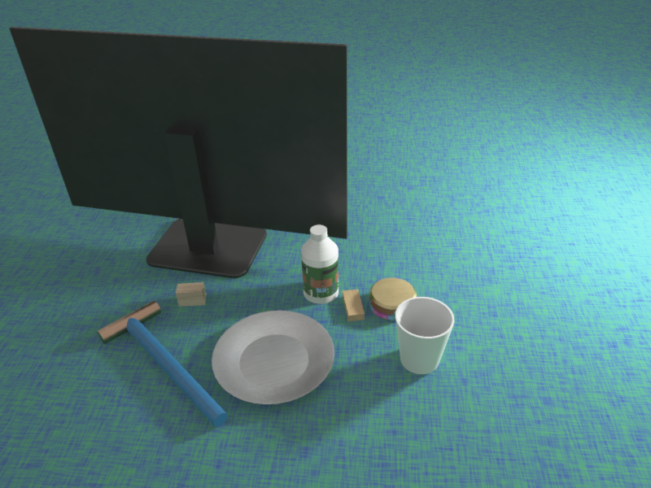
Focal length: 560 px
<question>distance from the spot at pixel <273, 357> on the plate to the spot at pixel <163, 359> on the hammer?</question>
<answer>Just about 0.178 m.</answer>
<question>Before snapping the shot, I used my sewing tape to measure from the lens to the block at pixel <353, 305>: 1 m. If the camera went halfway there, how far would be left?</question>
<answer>That comes to 0.5 m.</answer>
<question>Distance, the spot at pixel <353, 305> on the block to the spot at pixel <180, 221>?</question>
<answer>It comes to 0.462 m.</answer>
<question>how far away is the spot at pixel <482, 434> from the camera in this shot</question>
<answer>Depth: 0.804 m.</answer>
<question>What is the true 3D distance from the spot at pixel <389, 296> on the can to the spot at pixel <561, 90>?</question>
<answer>I get 1.163 m.</answer>
